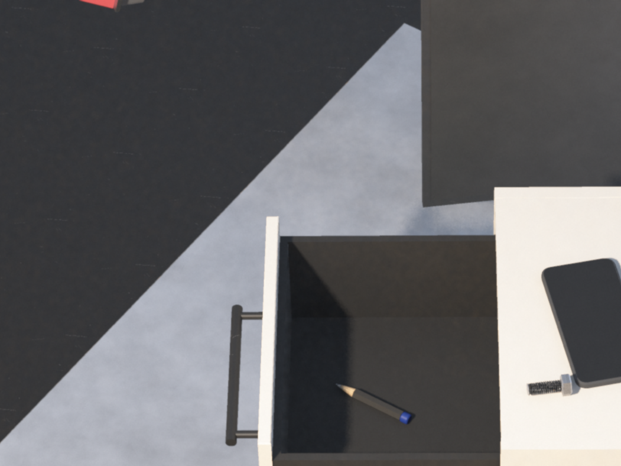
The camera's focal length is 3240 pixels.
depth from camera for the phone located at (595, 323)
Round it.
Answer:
10 feet
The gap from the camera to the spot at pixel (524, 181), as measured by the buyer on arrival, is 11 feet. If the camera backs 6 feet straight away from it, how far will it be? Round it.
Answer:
17 feet
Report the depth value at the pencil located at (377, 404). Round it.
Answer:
10 feet
